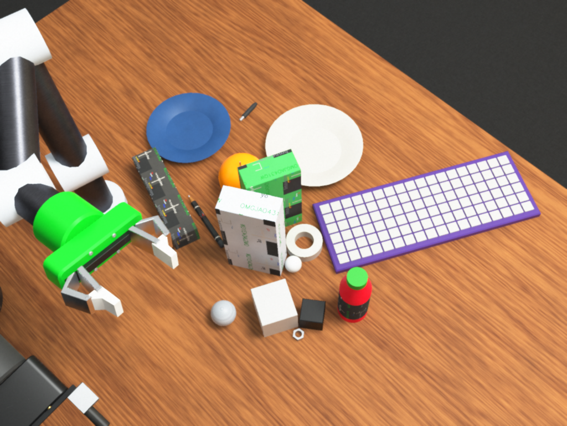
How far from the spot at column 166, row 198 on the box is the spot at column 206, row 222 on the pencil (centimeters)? about 7.9 centimeters
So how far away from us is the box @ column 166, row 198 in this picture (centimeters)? about 117.4 centimeters
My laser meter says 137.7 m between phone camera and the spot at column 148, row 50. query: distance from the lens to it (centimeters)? It looks closer to 137.7 centimeters, so I'd double-check that 137.7 m.
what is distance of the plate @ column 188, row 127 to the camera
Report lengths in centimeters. about 128.2 centimeters
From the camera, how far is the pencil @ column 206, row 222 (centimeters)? about 118.3 centimeters
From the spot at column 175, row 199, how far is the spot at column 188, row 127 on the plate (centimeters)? about 17.2 centimeters
